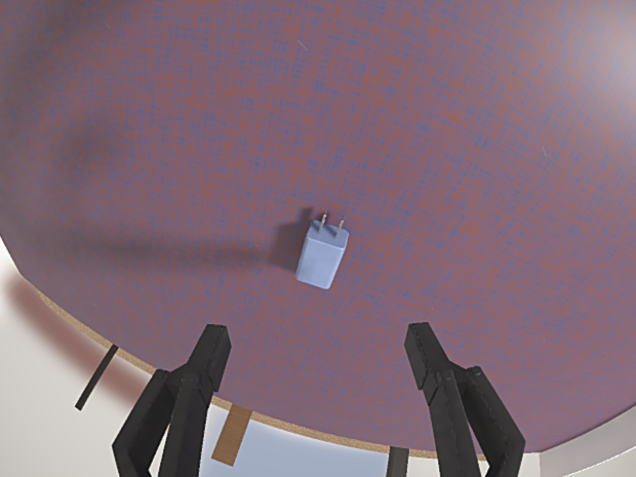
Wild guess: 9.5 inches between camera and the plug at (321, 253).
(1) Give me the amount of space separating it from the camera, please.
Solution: 8.3 inches.
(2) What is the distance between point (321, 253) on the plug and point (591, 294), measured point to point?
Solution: 11 inches.
